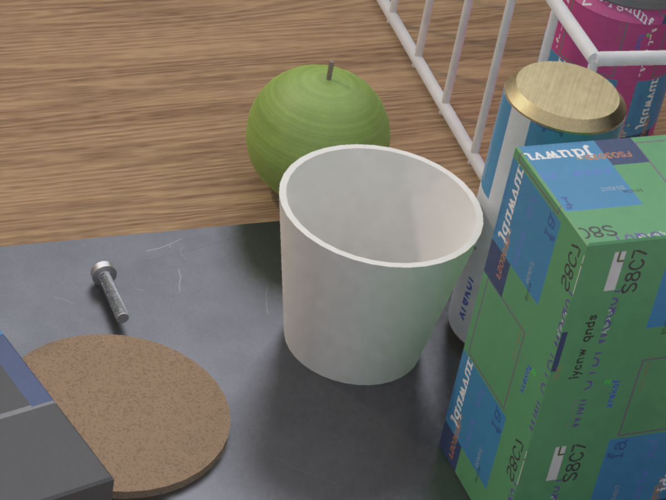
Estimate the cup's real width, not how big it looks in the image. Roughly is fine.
Roughly 8 cm.
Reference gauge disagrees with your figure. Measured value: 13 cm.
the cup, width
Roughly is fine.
13 cm.
